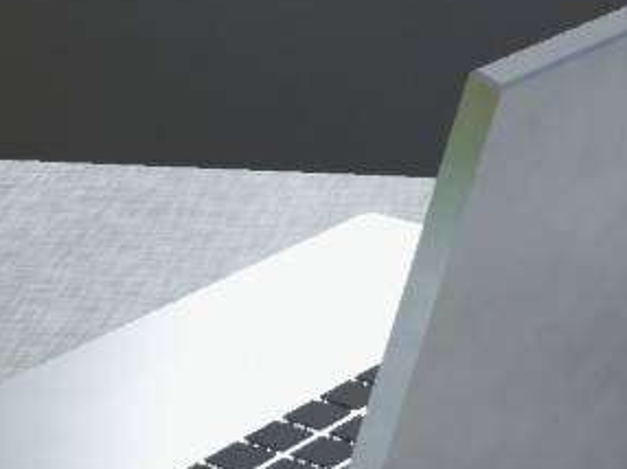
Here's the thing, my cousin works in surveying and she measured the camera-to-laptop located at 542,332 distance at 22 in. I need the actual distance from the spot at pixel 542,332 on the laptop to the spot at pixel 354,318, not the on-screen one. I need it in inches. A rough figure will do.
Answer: Approx. 12 in
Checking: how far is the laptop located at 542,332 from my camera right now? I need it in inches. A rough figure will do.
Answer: 22 in
